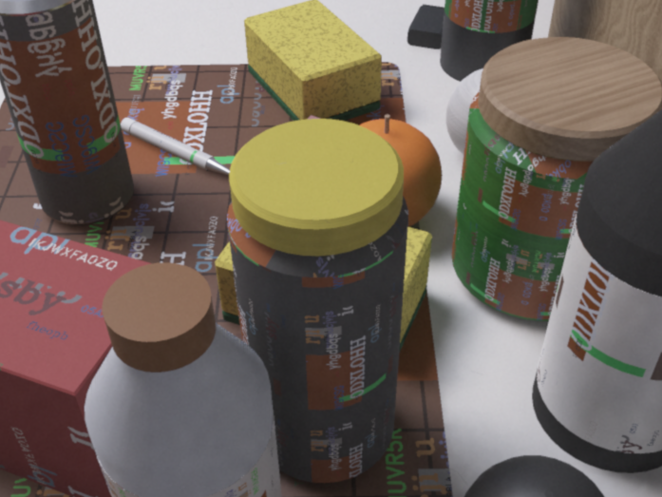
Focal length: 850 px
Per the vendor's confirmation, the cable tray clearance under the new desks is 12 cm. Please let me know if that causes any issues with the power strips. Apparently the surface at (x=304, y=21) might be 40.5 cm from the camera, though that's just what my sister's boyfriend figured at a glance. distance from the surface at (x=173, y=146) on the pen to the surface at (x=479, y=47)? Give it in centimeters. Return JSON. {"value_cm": 20.7}
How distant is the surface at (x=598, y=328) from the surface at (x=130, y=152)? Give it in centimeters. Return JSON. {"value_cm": 31.7}
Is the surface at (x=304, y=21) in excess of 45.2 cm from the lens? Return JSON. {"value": true}
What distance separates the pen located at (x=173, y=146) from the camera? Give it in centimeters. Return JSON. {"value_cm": 51.1}
